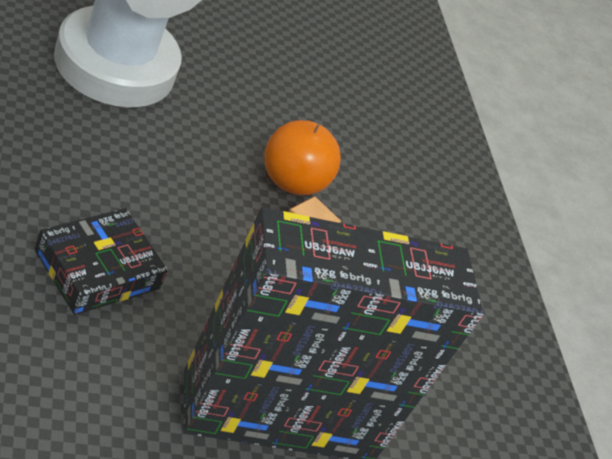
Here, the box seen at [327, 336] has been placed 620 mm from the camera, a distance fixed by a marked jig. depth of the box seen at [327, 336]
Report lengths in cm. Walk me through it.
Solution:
Depth = 62.0 cm (your figure)
No estimate is needed, so the answer is 62.0 cm.
